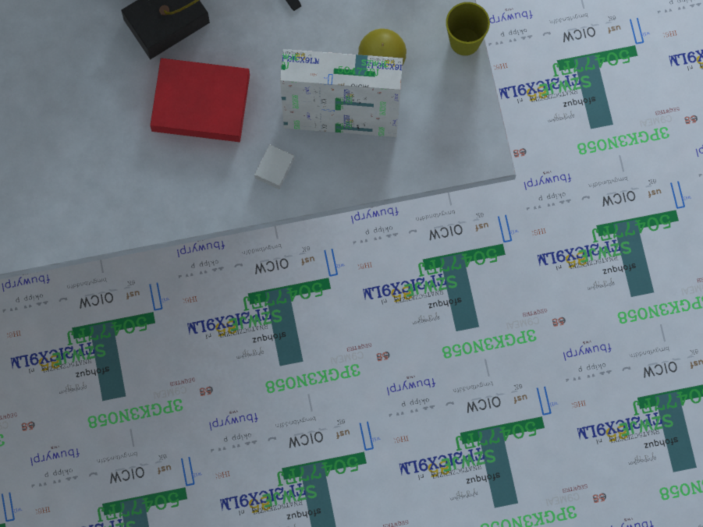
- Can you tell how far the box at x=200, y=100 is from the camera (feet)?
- ~13.6 feet.
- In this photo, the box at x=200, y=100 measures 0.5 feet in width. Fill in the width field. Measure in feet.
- 0.5 feet.
